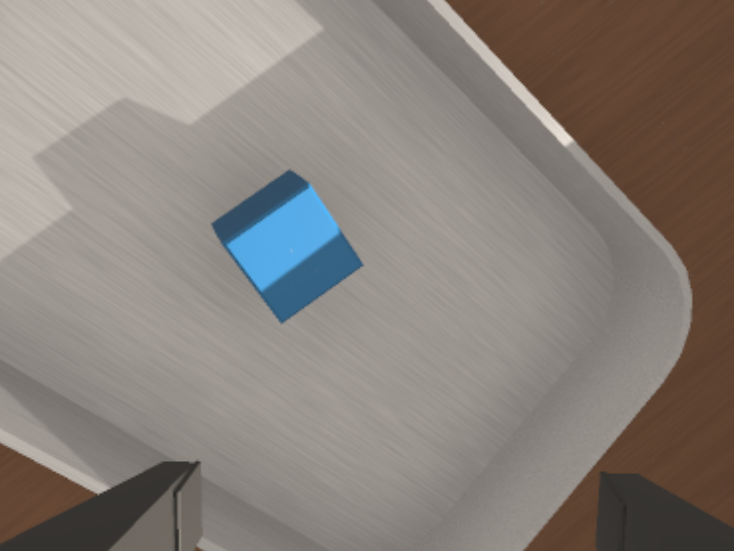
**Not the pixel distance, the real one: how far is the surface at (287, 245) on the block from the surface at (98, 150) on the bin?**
Somewhere around 7.4 cm.

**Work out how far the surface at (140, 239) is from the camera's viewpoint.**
The surface at (140, 239) sits about 28.6 cm away.

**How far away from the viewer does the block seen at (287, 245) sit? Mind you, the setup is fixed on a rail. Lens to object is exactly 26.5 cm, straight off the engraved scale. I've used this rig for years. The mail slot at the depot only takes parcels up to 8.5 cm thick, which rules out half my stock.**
That's 26.5 cm.

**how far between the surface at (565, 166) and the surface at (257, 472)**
It comes to 17.4 cm.

